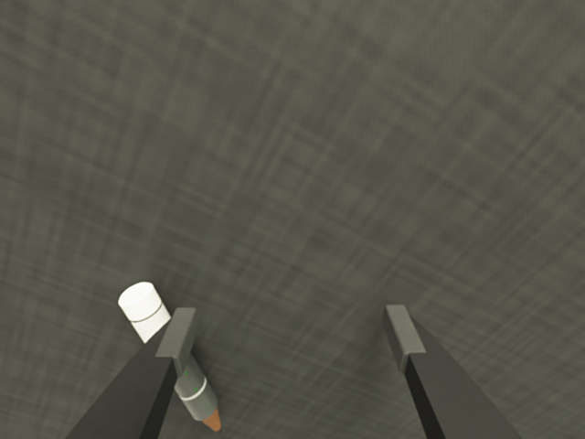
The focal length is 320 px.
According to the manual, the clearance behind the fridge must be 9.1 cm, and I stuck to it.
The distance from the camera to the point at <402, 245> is 12 cm.
